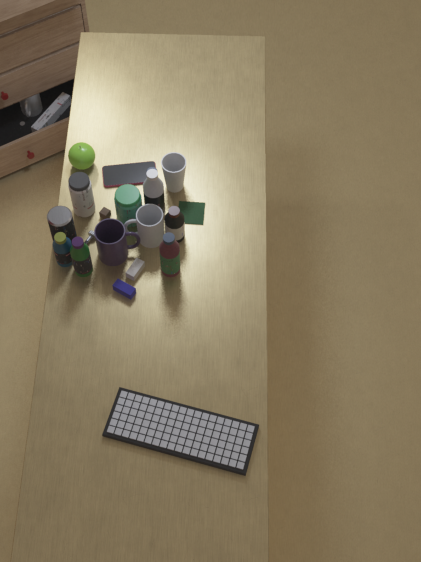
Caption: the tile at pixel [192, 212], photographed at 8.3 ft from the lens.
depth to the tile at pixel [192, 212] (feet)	8.3
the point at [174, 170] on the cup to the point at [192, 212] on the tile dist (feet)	0.4
